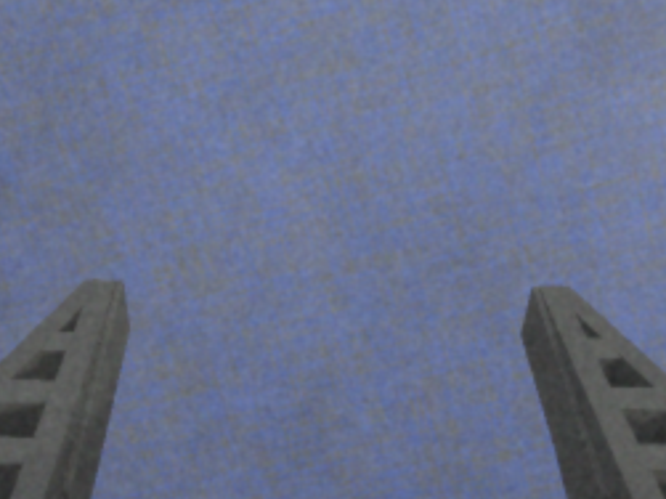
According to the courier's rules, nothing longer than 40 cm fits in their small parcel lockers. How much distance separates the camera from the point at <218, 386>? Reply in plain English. 25.6 cm, roughly.
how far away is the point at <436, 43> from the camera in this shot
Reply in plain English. The point at <436, 43> sits about 22.3 cm away.
